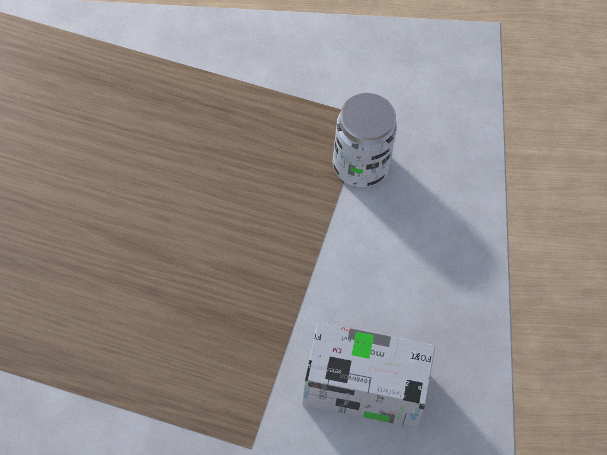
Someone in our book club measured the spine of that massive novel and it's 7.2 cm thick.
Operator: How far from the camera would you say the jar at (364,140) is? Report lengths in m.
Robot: around 1.47 meters
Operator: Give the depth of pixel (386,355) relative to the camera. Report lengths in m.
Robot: around 1.39 meters
